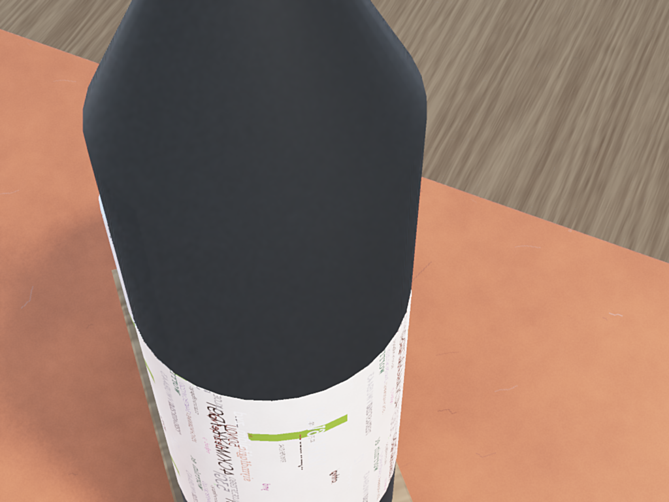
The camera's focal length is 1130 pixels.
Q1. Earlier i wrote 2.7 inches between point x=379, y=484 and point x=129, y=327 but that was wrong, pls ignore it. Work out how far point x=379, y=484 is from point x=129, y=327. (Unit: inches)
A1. 6.4

